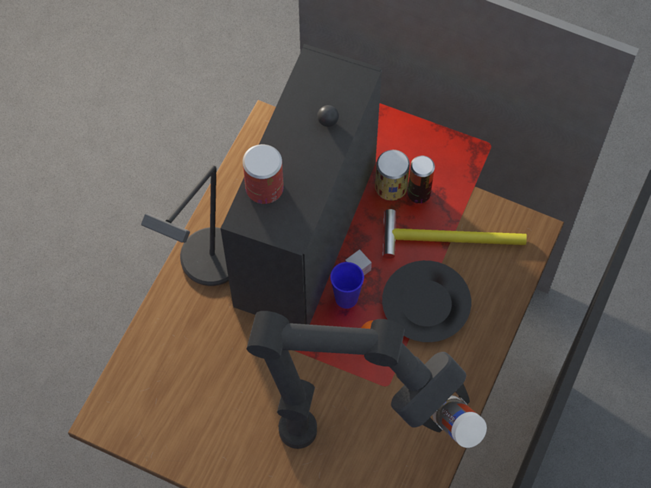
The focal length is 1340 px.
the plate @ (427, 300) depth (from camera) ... 2.92 metres
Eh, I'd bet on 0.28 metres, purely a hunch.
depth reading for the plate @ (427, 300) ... 2.92 metres
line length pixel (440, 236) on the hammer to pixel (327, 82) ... 0.47 metres
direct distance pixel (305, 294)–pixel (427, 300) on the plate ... 0.33 metres
